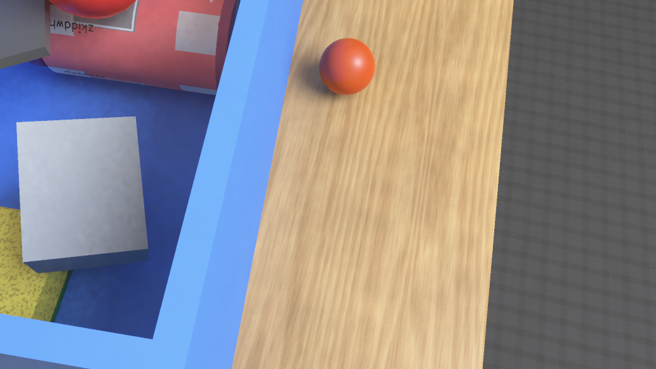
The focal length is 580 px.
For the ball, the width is 1.6 inches.
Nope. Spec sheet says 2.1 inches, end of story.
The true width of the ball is 2.1 inches.
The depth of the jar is 20 inches.
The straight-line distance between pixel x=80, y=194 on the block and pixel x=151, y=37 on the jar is 6.7 inches.
